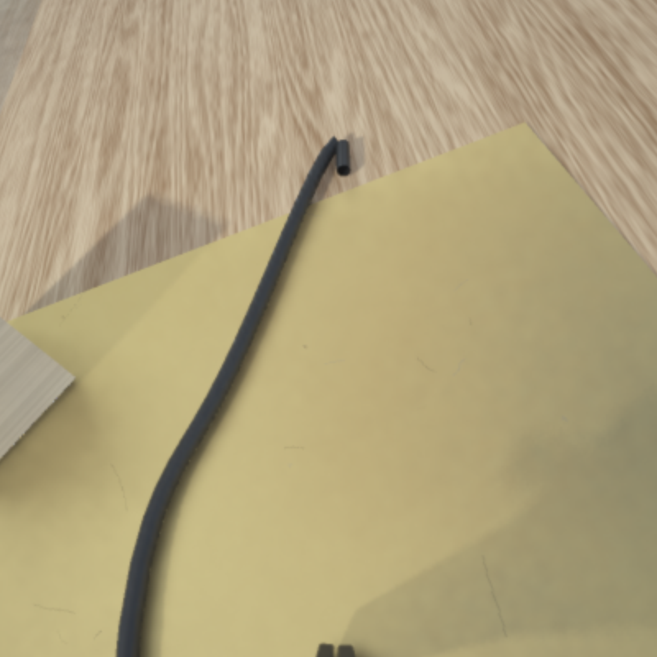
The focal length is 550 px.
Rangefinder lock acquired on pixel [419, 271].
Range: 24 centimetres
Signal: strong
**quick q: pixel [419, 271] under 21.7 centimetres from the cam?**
no

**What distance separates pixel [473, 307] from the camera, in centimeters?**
about 22.2 centimetres

